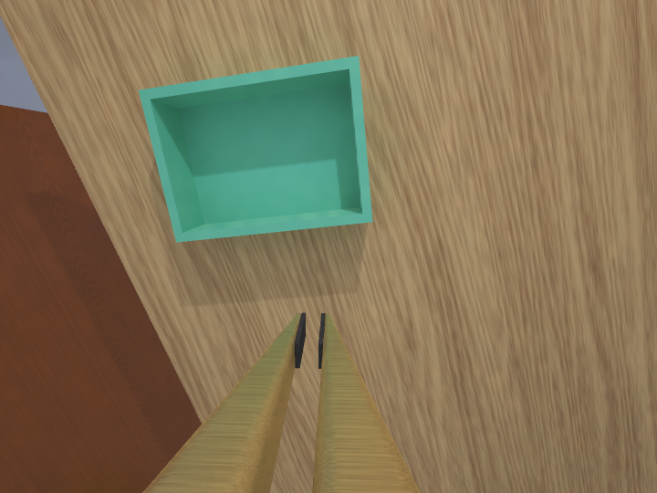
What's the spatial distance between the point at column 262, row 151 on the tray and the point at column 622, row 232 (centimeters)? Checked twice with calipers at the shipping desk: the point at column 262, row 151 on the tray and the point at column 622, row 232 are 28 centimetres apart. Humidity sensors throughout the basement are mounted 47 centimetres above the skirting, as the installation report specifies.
28 centimetres
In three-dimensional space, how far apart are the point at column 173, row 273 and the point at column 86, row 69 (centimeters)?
17 centimetres
